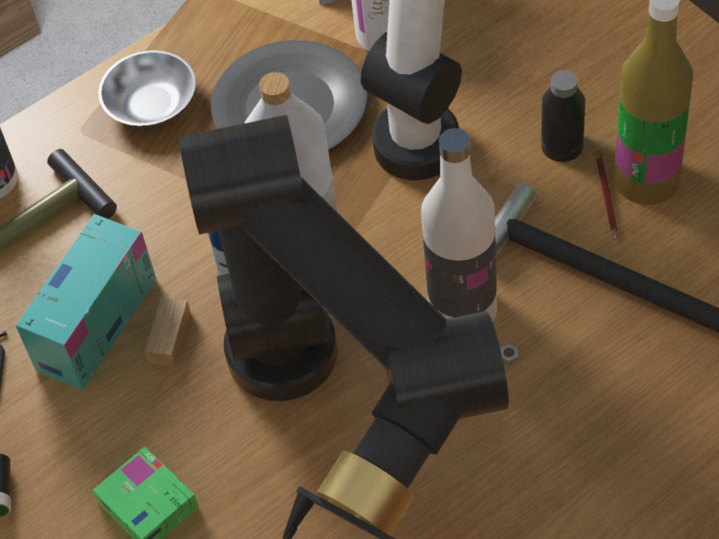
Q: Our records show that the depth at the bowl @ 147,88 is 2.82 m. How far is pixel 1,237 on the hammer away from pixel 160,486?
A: It comes to 0.52 m.
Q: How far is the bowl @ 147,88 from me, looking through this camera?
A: The camera is 2.82 m from the bowl @ 147,88.
